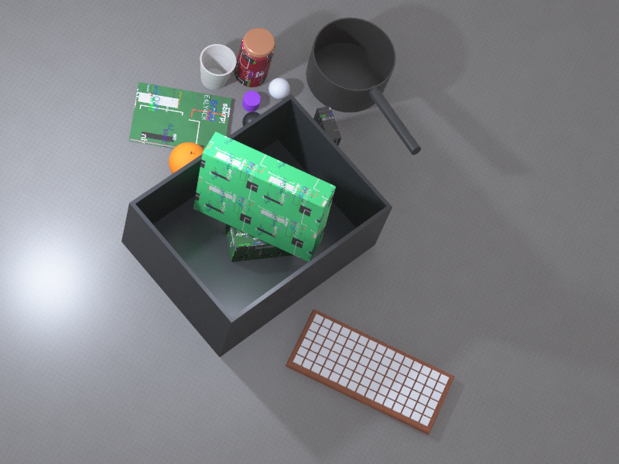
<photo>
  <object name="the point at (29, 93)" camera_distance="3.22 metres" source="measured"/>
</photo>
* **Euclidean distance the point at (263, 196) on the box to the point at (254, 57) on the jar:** 0.29 metres.
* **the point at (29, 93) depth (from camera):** 3.22 metres.
